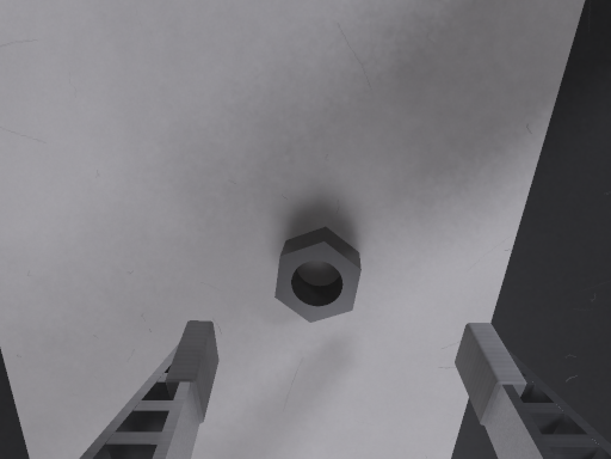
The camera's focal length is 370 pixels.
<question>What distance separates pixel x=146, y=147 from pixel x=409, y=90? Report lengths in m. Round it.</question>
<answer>About 0.11 meters</answer>
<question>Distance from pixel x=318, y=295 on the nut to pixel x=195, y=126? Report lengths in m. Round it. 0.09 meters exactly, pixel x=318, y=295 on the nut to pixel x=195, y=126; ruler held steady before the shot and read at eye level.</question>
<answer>0.09 meters</answer>
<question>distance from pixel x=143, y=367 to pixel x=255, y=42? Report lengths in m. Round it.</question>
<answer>About 0.17 meters</answer>
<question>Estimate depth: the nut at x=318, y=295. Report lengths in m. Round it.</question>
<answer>About 0.17 meters</answer>
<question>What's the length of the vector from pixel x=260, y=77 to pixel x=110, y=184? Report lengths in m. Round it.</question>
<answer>About 0.08 meters</answer>
